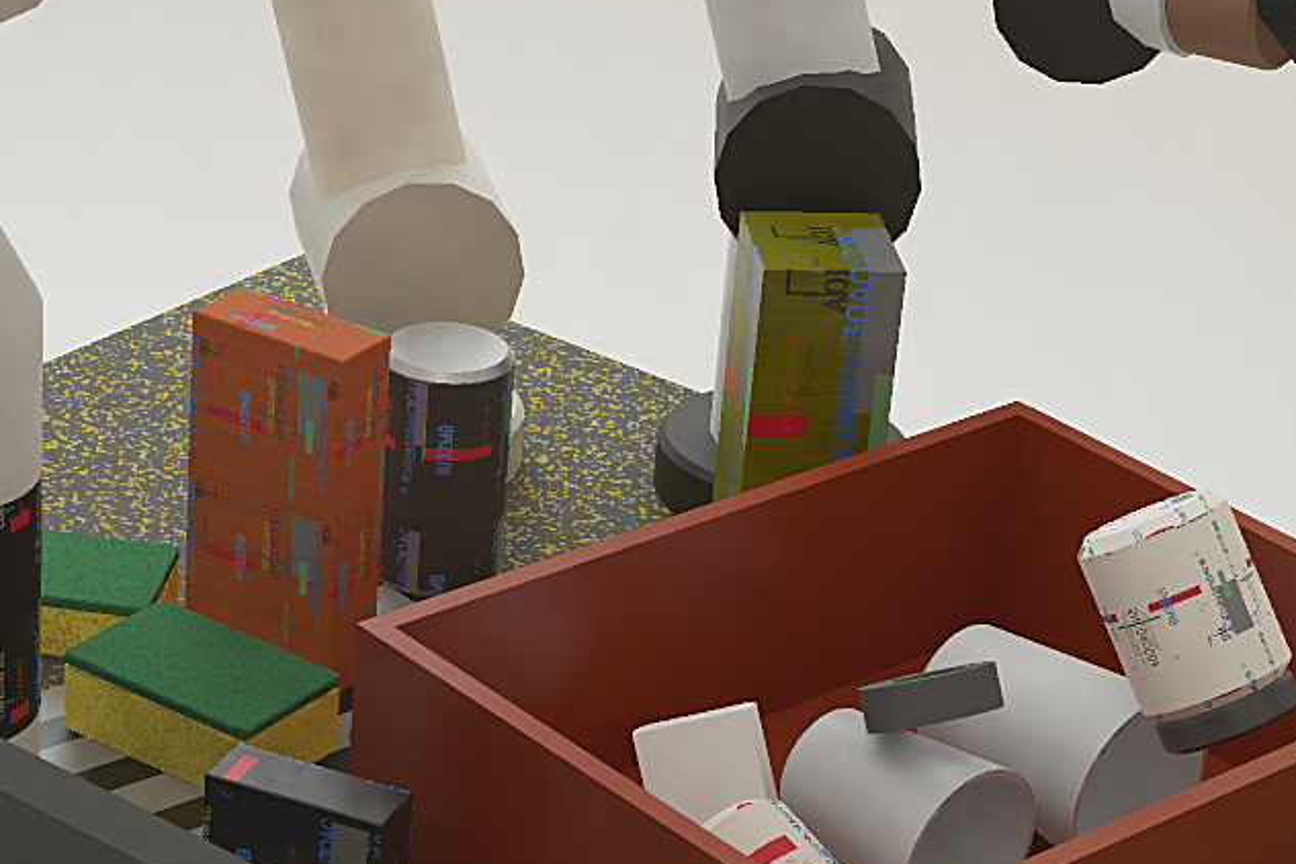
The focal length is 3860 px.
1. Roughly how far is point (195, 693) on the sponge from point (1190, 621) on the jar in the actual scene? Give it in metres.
0.44 m.
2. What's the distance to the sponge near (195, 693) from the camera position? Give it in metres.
1.71 m.
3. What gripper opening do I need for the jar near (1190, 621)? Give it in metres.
0.06 m.
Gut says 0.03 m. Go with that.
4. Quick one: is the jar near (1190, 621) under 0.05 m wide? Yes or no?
No.
